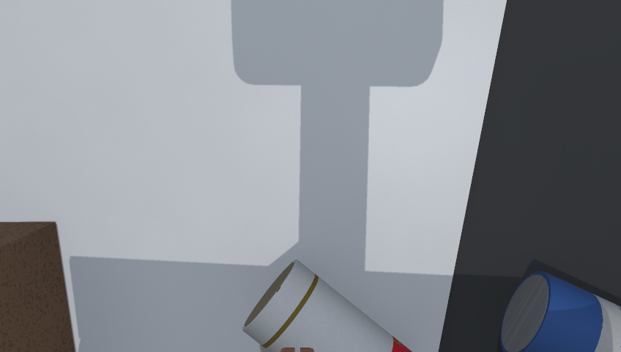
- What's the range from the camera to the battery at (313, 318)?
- 14.2 cm
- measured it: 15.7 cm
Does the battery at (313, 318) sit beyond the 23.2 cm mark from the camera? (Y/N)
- N
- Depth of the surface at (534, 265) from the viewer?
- 17.2 cm
